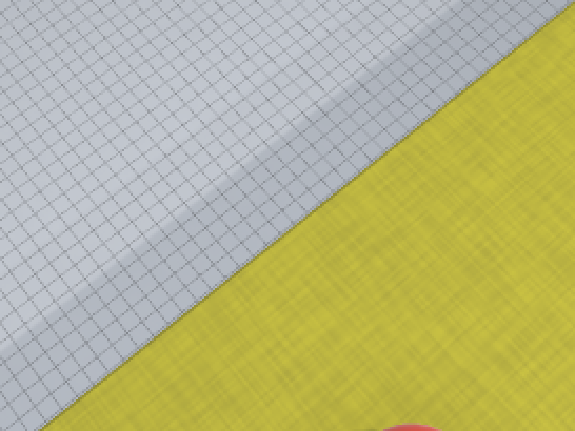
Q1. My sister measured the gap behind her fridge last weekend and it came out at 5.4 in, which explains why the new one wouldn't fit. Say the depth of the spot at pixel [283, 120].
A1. Around 53.2 in.

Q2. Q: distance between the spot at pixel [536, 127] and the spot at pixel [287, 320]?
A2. Around 6.5 in.

